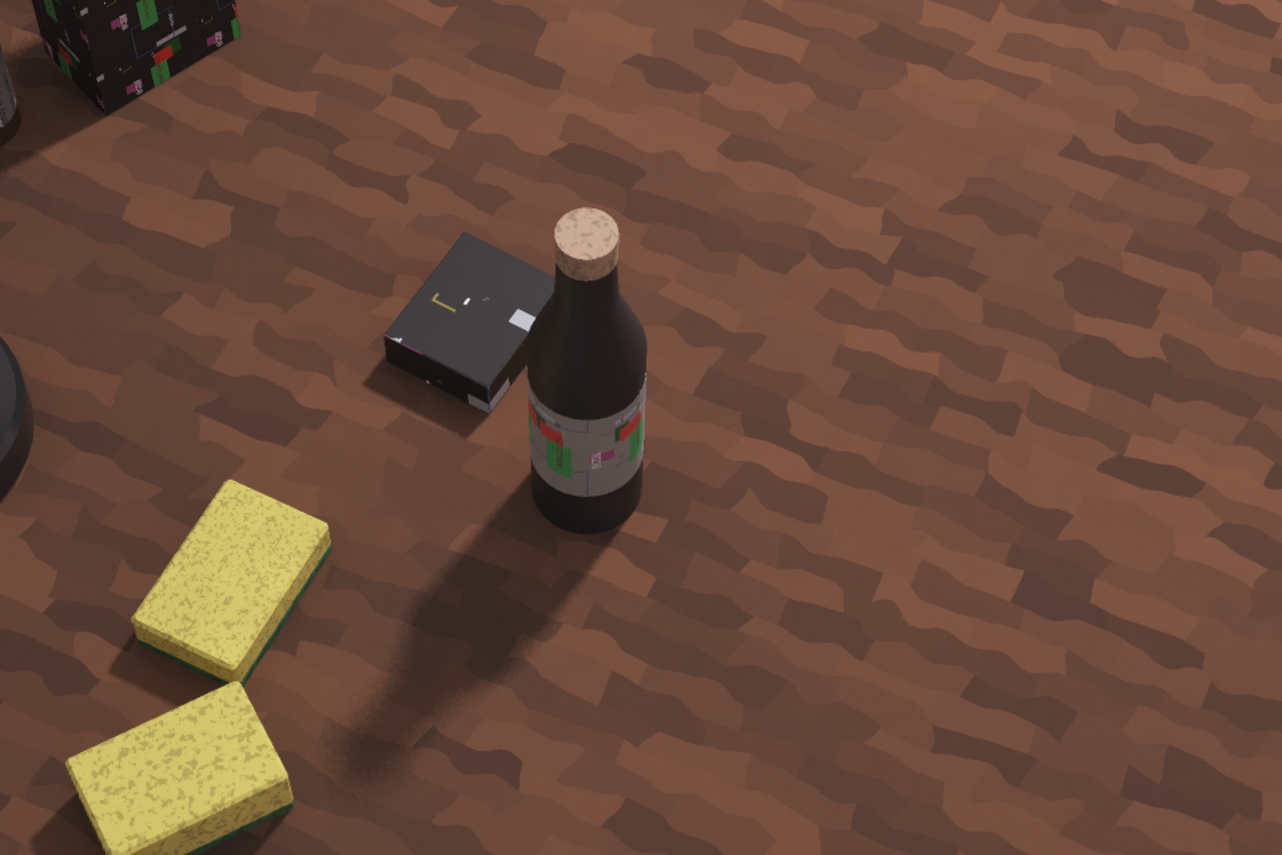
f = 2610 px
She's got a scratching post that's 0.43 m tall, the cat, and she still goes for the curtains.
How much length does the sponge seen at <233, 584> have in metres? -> 0.1 m
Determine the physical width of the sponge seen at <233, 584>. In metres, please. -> 0.07 m
